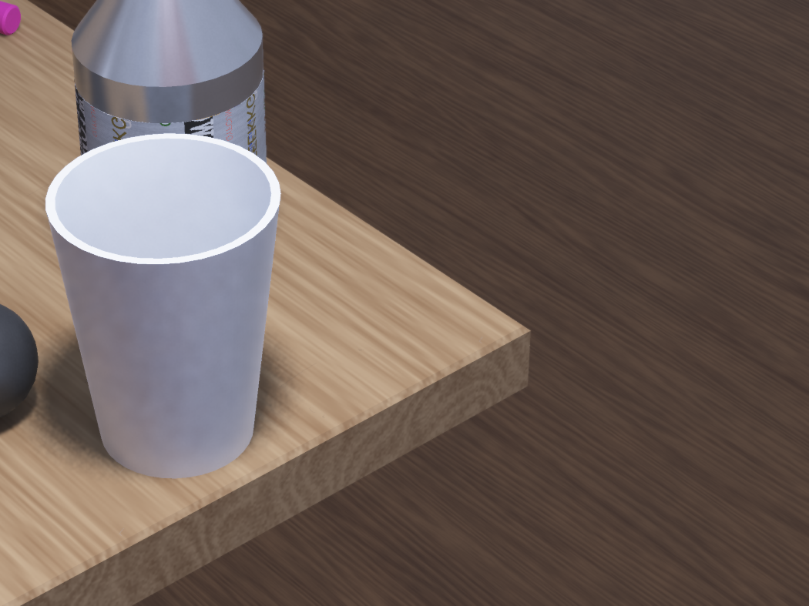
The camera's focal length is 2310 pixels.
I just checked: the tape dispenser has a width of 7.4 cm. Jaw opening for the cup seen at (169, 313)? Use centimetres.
6.6

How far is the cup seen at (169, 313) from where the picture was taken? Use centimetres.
73.3

